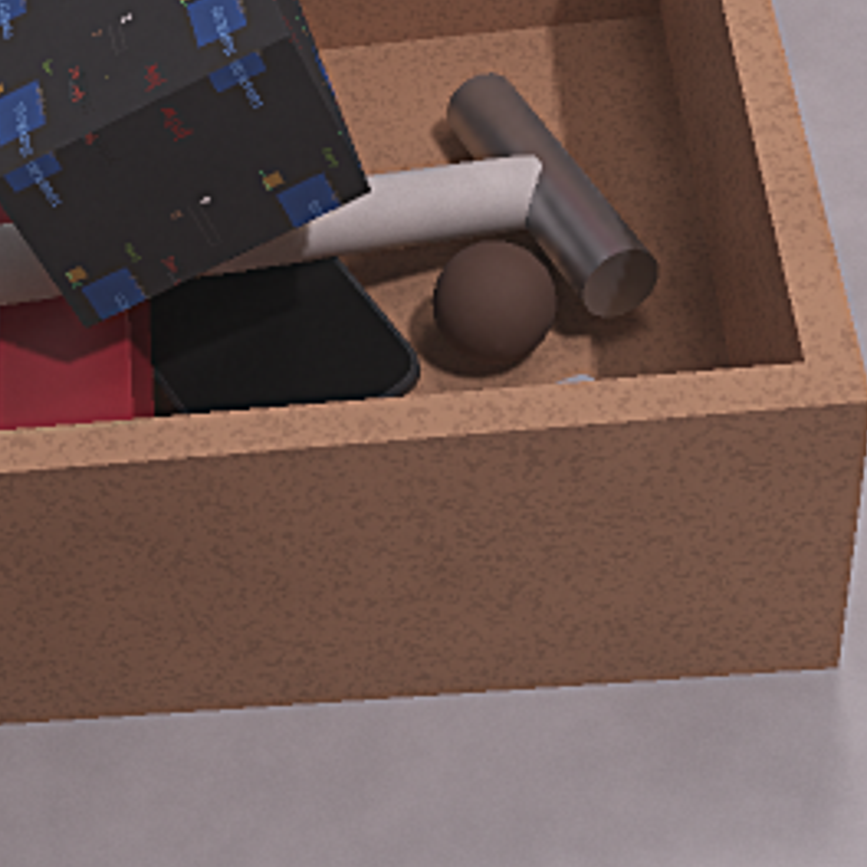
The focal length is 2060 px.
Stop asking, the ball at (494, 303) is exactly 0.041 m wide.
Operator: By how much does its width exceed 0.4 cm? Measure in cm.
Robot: 3.7
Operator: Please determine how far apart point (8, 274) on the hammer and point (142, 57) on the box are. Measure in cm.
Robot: 9.4
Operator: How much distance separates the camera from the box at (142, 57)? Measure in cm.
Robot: 62.3
